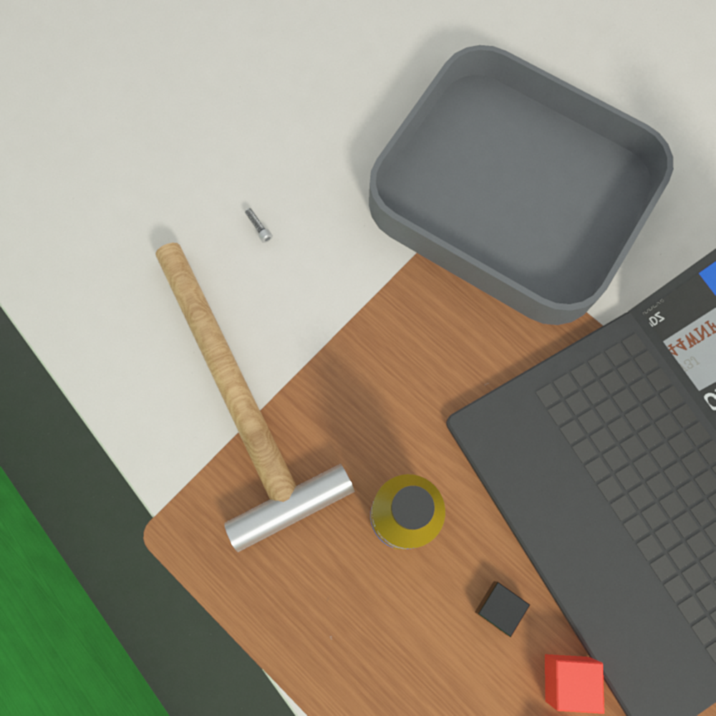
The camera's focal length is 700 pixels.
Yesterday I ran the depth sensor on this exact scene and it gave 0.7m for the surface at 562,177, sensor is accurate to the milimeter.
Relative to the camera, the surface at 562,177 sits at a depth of 0.7m.
